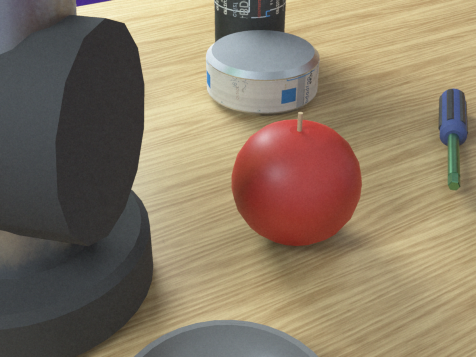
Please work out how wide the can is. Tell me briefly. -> The can has a width of 82 mm.
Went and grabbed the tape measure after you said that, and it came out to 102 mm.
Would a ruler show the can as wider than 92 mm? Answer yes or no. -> Yes.
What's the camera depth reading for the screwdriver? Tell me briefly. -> The distance between the lens and the screwdriver is 562 mm.
